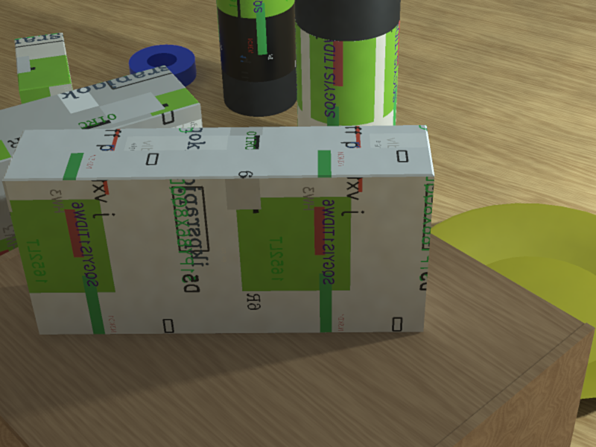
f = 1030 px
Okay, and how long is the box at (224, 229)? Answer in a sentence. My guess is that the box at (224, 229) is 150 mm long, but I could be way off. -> The longest visible dimension of the box at (224, 229) is 185 mm.
